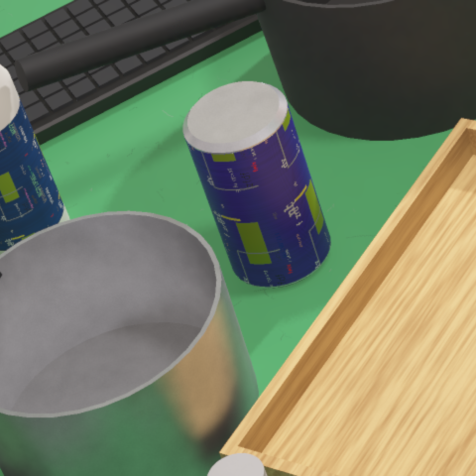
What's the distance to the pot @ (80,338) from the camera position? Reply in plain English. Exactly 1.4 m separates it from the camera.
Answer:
The depth is 1.4 m.
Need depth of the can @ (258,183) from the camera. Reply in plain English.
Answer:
That's 1.3 m.
